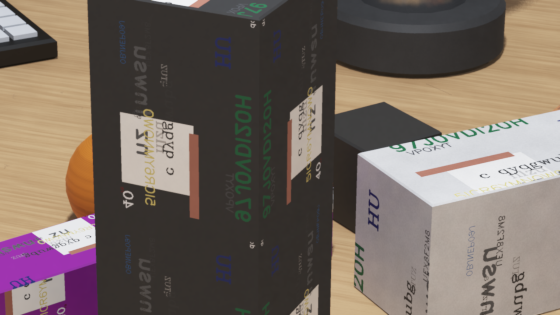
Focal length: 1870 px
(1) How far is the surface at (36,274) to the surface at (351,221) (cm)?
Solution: 19.6 cm
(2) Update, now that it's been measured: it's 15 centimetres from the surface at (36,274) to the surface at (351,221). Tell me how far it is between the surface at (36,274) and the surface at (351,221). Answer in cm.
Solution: 15 cm
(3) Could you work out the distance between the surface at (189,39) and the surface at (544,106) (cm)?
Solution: 35.8 cm
